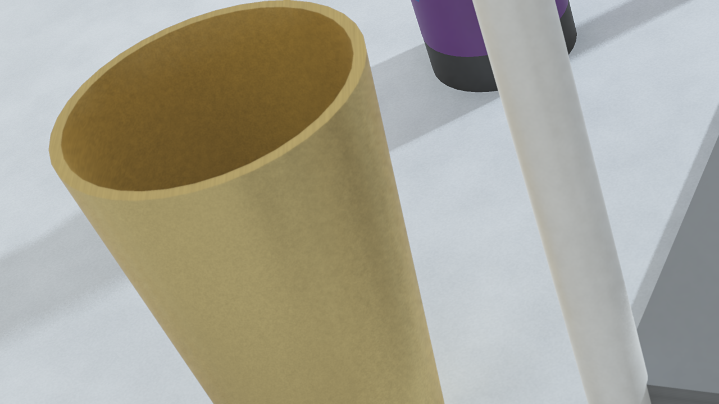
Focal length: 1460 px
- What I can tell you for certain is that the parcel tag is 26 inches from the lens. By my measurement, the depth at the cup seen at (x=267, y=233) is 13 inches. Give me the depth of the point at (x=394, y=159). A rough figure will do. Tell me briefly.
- The distance from the camera to the point at (x=394, y=159) is 21 inches.
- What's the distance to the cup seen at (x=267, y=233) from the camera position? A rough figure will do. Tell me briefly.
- The distance between the lens and the cup seen at (x=267, y=233) is 13 inches.
